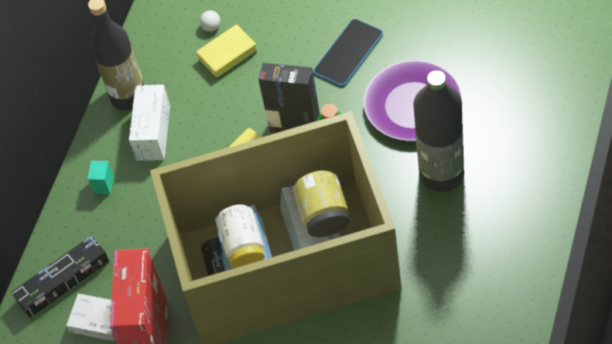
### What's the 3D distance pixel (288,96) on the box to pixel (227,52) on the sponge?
The distance is about 0.26 meters.

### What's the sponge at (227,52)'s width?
Close to 0.07 meters.

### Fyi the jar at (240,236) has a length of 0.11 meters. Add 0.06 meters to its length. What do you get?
That comes to 0.17 meters.

